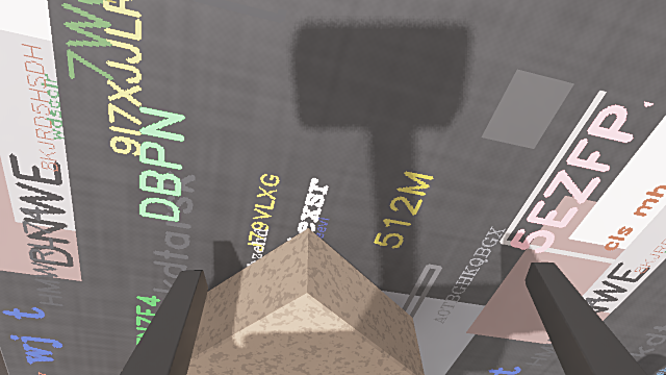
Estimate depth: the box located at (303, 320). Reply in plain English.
The box located at (303, 320) sits about 140 millimetres away.

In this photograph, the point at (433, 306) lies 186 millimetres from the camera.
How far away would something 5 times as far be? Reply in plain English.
That would be 930 millimetres.

